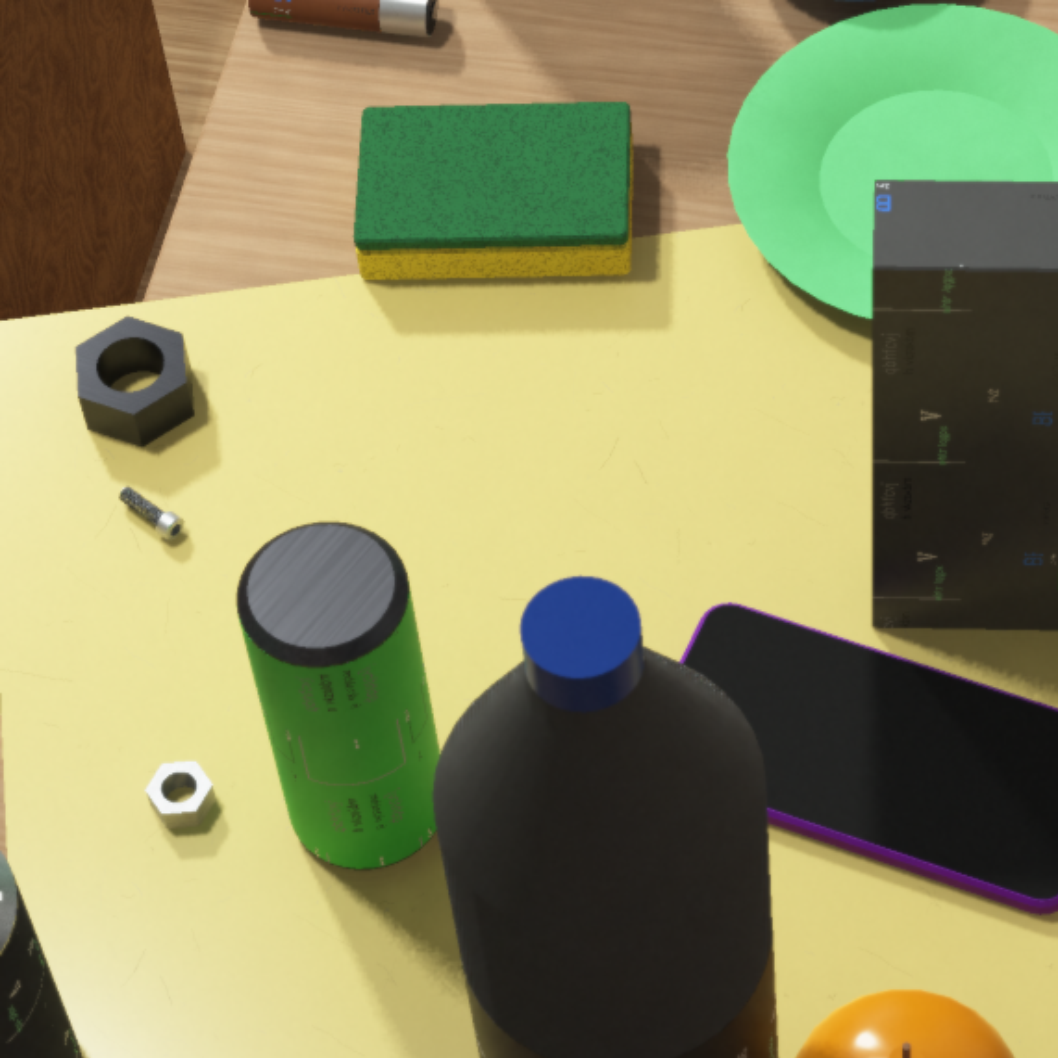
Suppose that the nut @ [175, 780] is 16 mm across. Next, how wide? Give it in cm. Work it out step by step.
Real size: about 1.6 cm (as stated)
No estimate is needed, so the answer is 1.6 cm.
